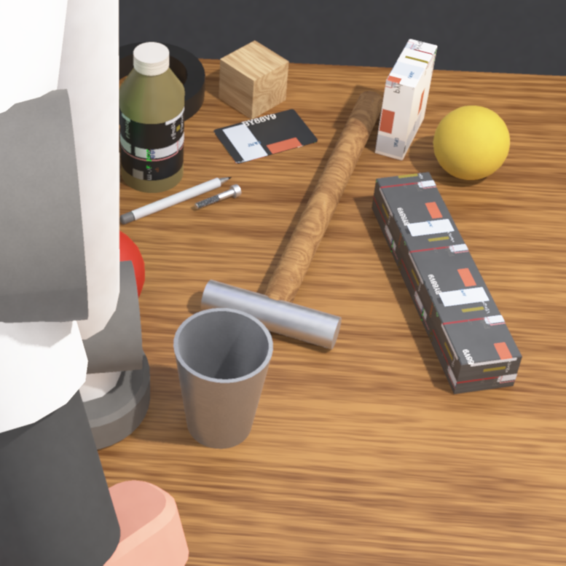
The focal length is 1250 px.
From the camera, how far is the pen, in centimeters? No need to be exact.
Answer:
~112 centimetres
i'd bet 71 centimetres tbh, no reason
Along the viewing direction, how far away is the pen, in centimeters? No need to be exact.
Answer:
~112 centimetres
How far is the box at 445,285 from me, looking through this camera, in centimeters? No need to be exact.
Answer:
~100 centimetres
